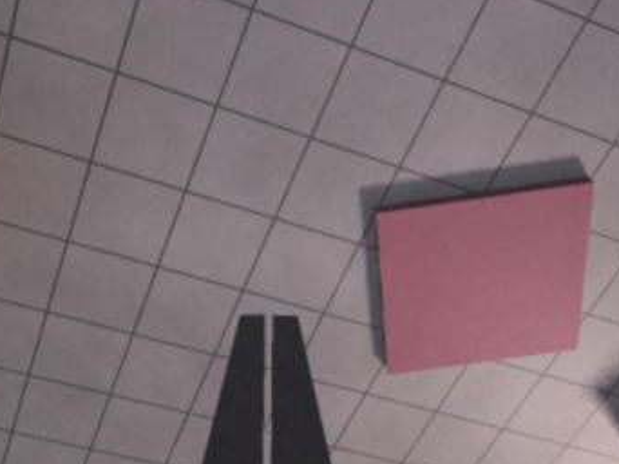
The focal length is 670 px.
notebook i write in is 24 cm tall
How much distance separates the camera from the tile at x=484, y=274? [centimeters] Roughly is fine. 24 cm
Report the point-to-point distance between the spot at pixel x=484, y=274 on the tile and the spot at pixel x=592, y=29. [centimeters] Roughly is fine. 9 cm
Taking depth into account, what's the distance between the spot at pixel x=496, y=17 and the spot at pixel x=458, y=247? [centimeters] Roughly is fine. 8 cm
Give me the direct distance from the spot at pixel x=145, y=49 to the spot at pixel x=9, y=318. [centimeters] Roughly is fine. 11 cm
